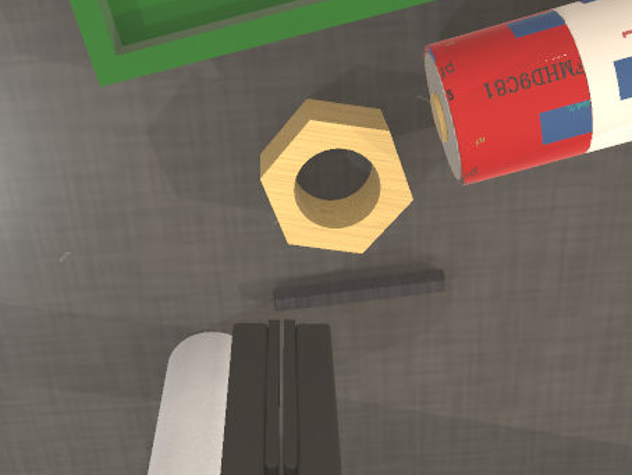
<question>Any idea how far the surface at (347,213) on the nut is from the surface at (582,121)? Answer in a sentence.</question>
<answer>It's about 6 centimeters.</answer>
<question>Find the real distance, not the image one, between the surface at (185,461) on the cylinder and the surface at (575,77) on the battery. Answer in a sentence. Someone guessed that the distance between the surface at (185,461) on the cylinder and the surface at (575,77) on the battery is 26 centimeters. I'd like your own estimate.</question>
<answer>I get 11.8 centimeters.</answer>
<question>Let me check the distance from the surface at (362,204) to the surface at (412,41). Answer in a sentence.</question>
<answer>It's about 4.1 centimeters.</answer>
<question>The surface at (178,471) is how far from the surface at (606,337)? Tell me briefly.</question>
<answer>About 12.9 centimeters apart.</answer>
